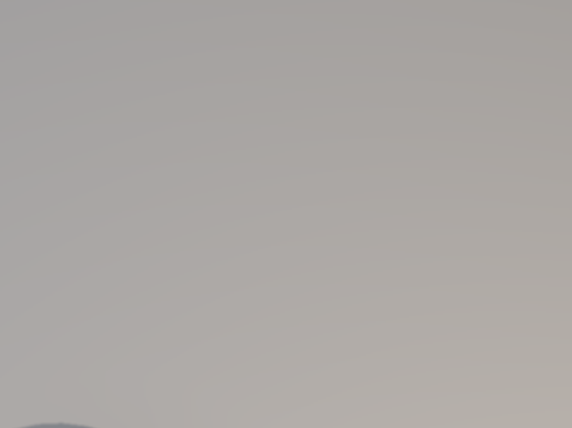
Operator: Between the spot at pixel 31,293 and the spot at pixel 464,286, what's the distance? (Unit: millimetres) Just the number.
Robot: 163
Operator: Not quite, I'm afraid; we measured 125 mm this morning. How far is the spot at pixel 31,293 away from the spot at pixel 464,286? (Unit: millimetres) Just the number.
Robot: 125
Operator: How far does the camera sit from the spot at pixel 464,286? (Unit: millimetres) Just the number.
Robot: 197
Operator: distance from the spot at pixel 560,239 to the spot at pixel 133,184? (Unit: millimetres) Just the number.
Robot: 122
